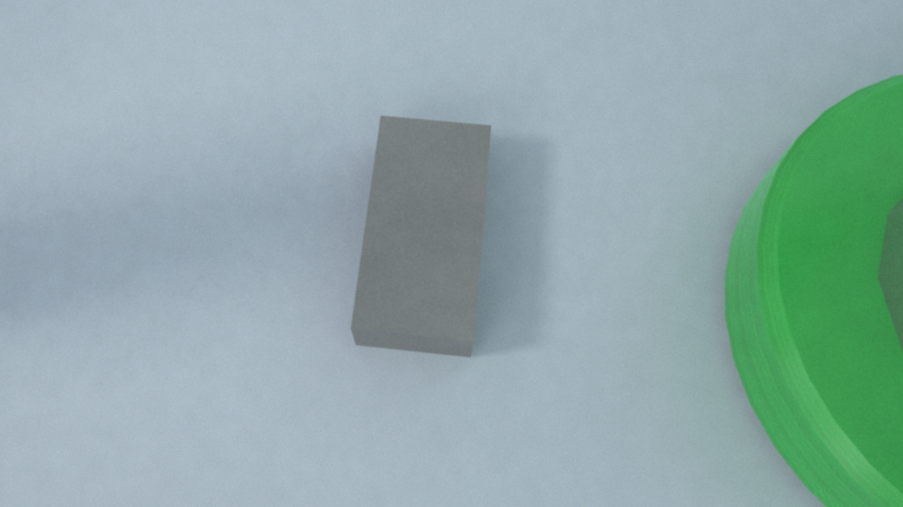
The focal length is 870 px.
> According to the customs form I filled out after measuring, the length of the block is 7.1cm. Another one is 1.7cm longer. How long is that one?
8.8cm.
